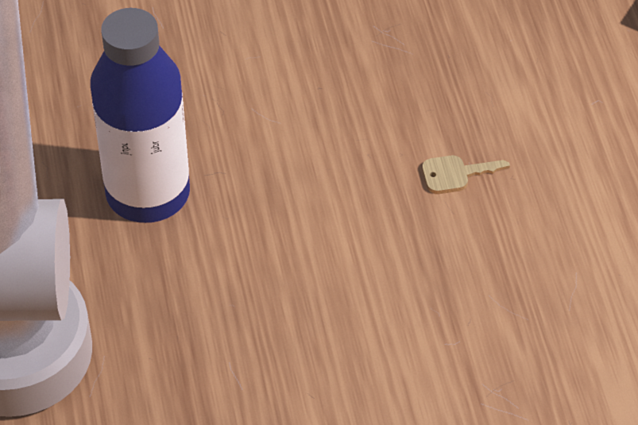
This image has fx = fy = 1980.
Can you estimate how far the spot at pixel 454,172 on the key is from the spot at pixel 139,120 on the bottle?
203 mm
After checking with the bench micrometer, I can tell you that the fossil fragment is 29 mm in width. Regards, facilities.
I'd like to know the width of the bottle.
49 mm
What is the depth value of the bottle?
1078 mm
